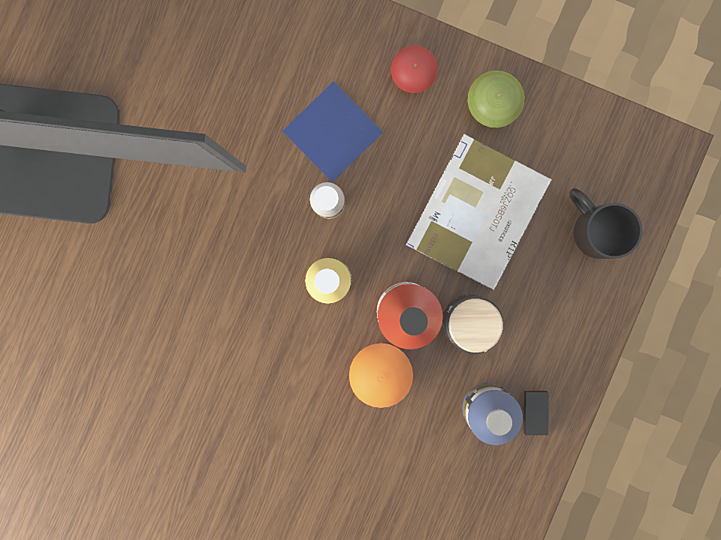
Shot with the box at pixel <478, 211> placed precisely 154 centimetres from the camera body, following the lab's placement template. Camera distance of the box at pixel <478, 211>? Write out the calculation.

Depth = 154.0 cm (from the question)
So the depth is 154.0 cm.
